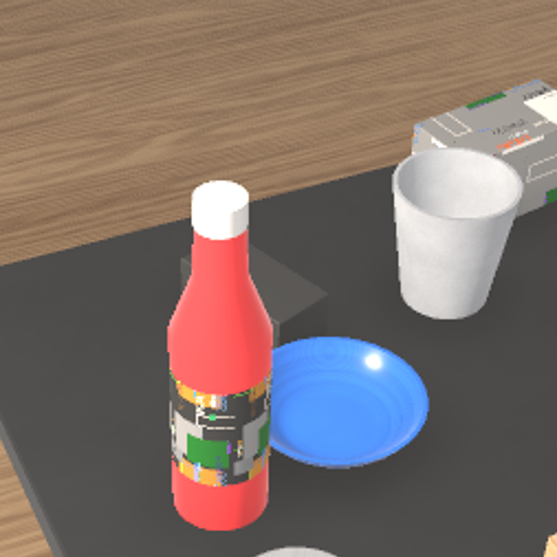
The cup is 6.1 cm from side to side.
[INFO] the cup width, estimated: 6.1 cm
